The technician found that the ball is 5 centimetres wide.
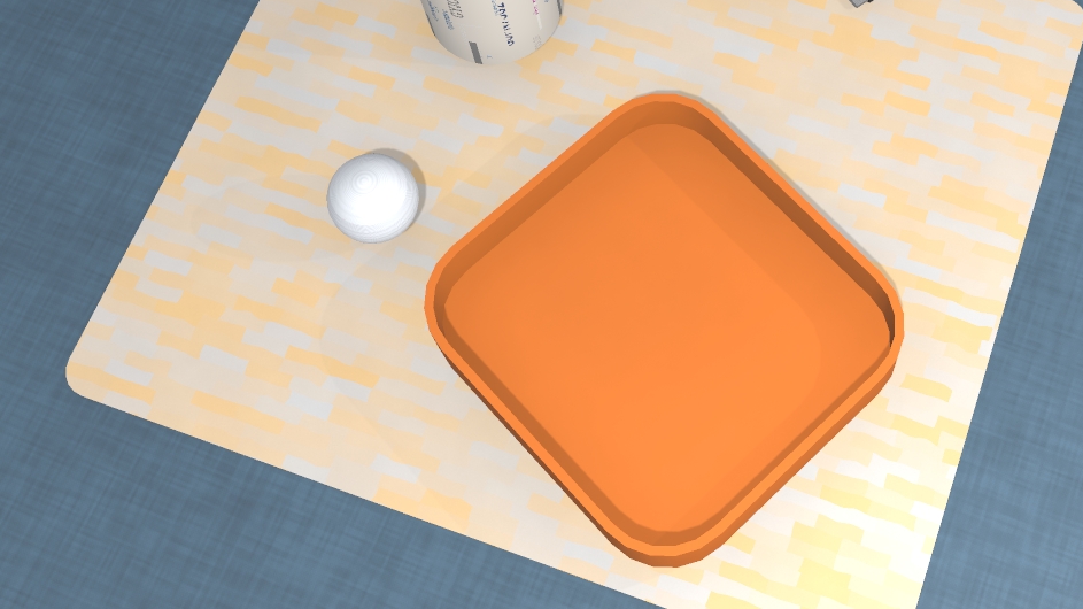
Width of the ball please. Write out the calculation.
Real span = 5.0 cm (as stated)
Answer: 5.0 cm
